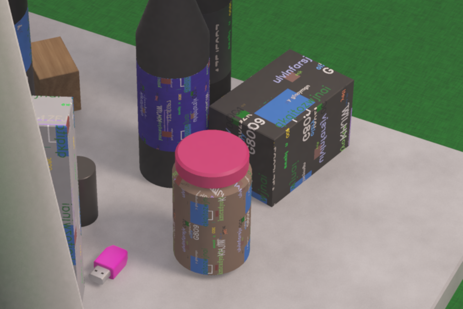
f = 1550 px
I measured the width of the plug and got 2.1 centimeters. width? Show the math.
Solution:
True size ≈ 2.1 cm (as stated)
Answer: 2.1 cm
